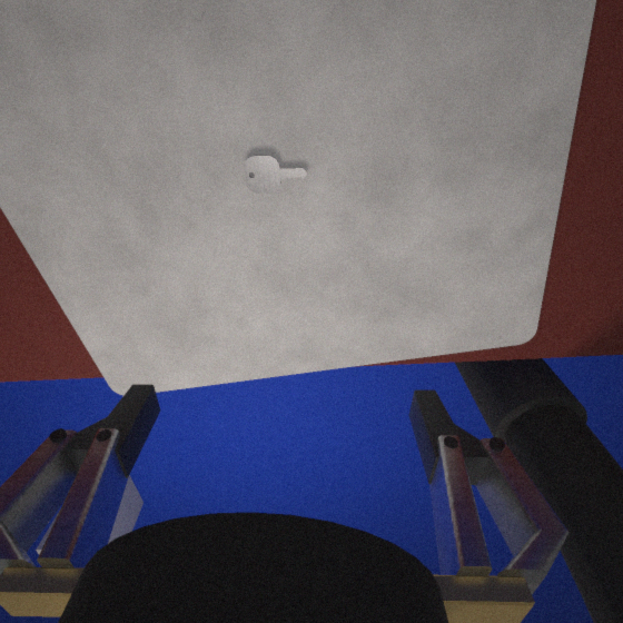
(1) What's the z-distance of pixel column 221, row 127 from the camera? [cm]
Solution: 24.7
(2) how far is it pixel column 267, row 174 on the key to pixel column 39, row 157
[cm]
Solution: 16
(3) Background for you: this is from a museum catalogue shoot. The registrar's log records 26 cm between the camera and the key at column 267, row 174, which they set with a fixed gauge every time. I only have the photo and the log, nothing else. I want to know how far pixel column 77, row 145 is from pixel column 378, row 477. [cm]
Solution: 148.7
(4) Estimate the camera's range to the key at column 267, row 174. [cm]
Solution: 26
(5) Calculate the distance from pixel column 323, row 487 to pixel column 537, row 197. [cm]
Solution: 145.6
